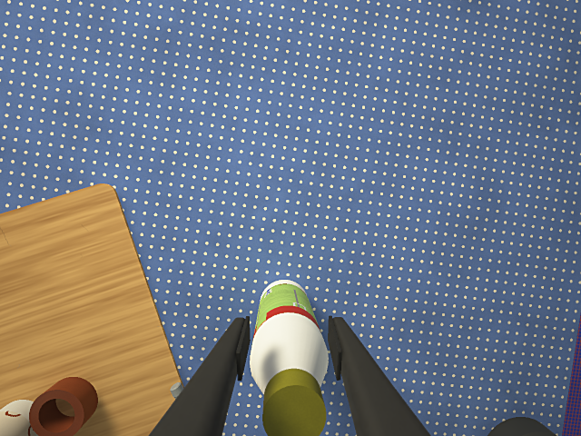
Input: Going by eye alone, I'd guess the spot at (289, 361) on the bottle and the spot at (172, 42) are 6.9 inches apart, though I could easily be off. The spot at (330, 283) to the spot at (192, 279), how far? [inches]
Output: 5.7
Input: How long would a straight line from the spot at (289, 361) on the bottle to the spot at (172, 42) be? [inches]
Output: 12
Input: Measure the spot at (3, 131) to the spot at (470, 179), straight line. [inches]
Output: 18.8
